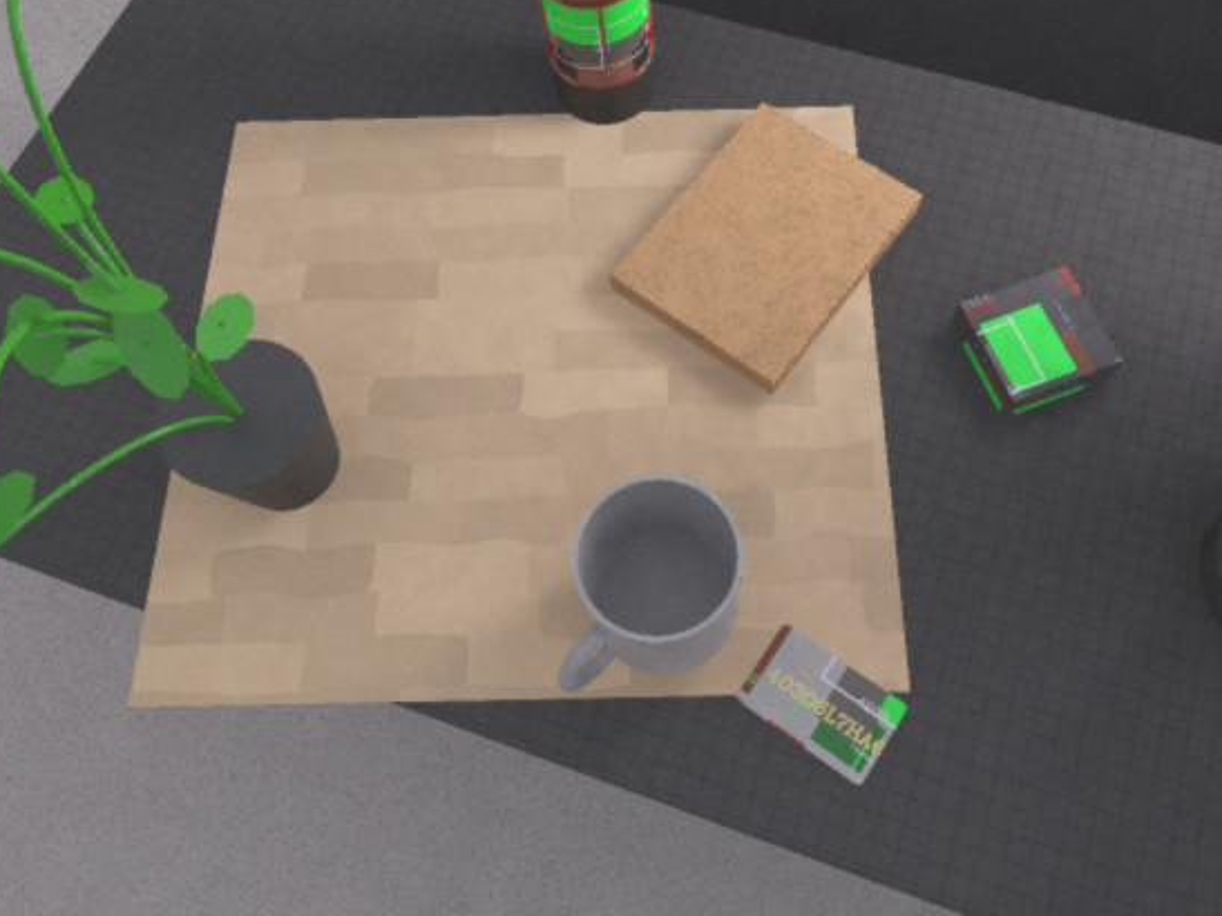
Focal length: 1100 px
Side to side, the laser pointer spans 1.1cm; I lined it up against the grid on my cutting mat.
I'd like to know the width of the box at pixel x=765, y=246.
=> 13.9cm
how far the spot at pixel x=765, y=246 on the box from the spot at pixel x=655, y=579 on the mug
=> 23.8cm
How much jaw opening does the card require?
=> 5.2cm
